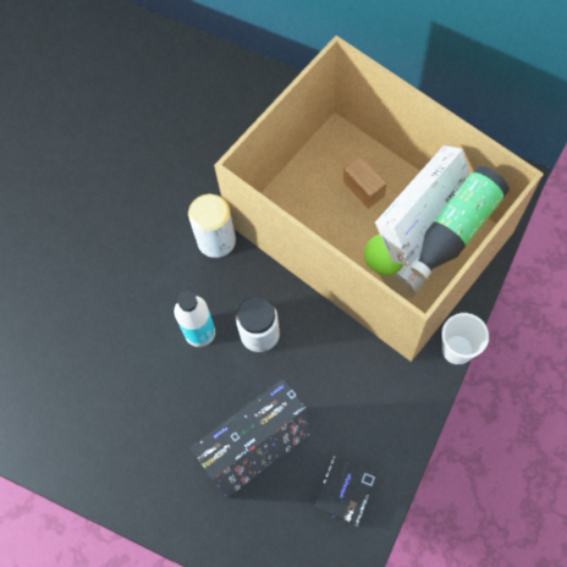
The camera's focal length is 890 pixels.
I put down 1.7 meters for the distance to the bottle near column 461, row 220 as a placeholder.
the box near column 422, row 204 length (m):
0.2
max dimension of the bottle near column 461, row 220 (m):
0.2
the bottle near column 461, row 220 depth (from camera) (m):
1.3
